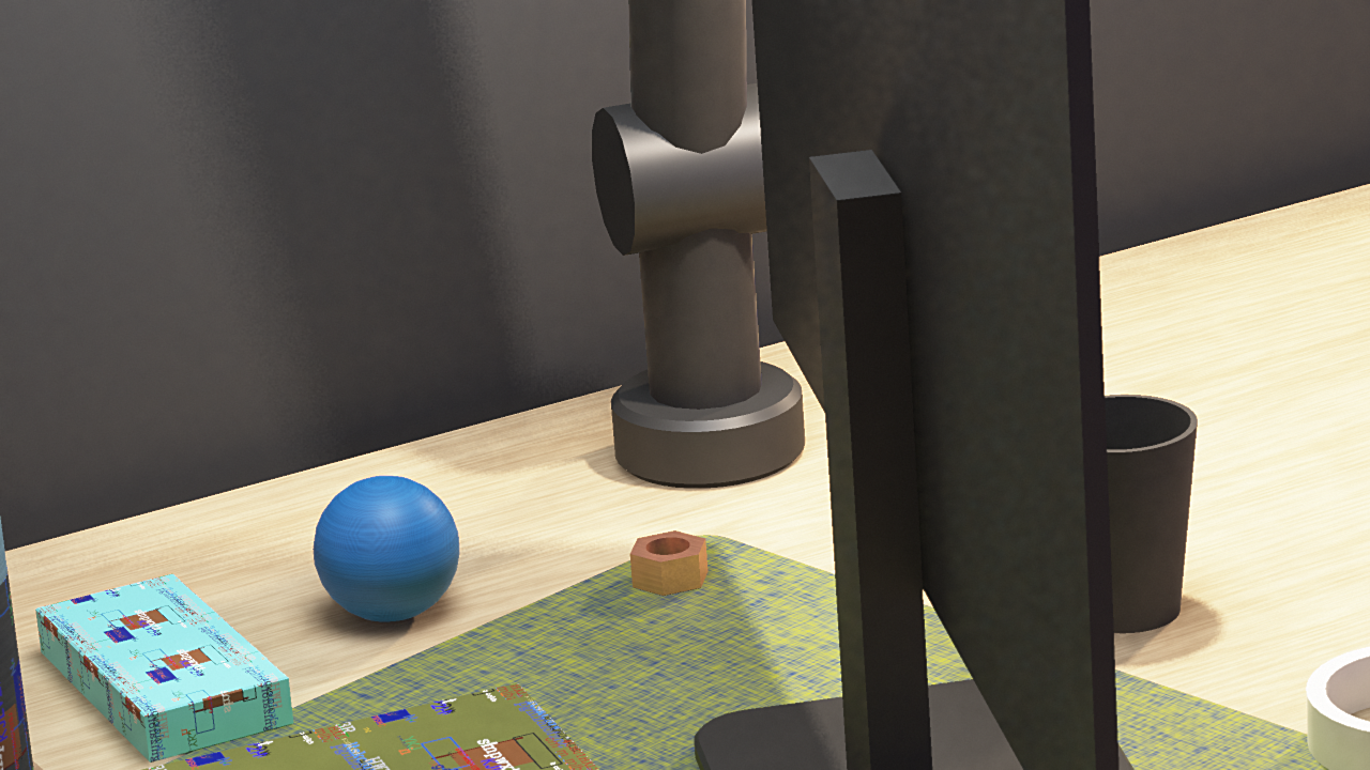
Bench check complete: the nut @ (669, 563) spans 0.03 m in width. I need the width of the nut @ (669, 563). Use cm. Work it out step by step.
True size ≈ 3.0 cm, as given
No estimate is needed, so the answer is 3.0 cm.
